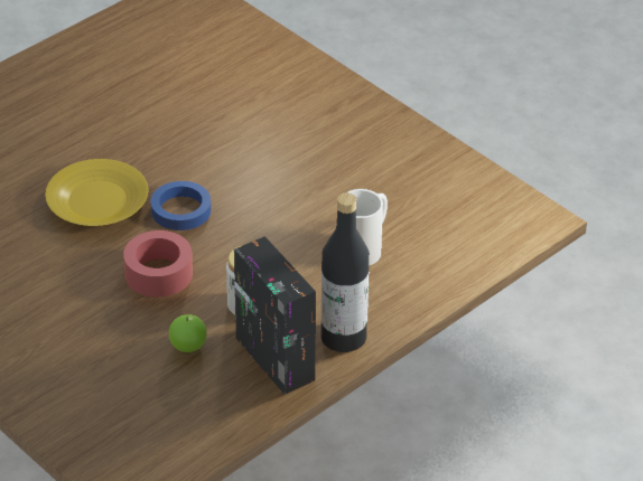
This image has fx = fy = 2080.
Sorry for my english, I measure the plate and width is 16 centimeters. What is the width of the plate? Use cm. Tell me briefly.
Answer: 16 centimeters, as you mentioned.
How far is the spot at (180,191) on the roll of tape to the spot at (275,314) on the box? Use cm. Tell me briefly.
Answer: Straight line: 46 centimeters.
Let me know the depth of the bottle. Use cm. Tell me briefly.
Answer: Depth: 296 centimeters.
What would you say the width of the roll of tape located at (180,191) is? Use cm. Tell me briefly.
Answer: 9 centimeters
